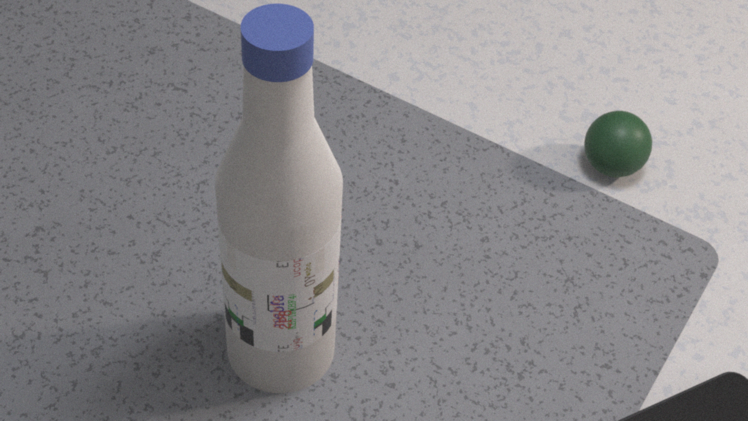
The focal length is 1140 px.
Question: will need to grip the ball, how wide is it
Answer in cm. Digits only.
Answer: 4.2

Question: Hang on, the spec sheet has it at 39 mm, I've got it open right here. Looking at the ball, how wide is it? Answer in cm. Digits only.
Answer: 3.9

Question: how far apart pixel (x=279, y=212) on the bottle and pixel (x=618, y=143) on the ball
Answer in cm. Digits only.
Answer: 26.2

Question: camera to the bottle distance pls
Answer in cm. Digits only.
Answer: 47.6

